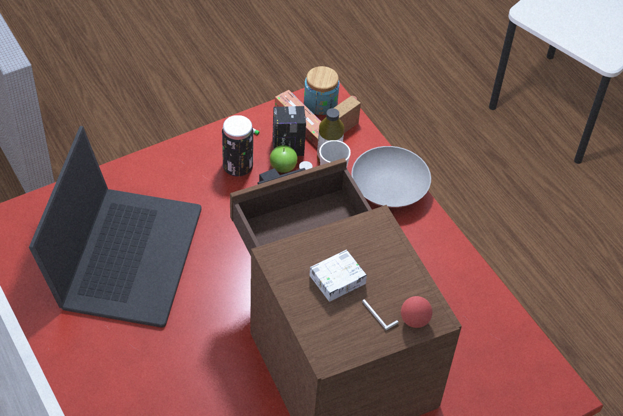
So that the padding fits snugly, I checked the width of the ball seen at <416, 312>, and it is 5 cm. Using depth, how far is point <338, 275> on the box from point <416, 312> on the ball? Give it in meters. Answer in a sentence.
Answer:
The straight-line distance between point <338, 275> on the box and point <416, 312> on the ball is 0.15m.
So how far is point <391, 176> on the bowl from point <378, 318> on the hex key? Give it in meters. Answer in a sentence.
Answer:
From point <391, 176> on the bowl to point <378, 318> on the hex key it is 0.6m.
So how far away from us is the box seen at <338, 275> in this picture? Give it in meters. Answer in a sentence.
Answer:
The box seen at <338, 275> has a depth from the camera of 1.91m.
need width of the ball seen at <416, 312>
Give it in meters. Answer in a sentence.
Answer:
For the ball seen at <416, 312>, the width is 0.05m.
